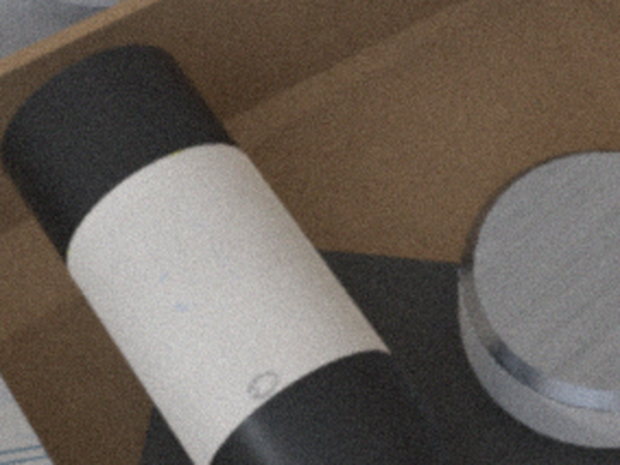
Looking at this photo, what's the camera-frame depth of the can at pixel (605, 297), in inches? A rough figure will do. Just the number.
19
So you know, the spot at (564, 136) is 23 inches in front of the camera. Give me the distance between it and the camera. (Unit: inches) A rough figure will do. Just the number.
23
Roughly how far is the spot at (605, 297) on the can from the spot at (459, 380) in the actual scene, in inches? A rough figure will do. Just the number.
2
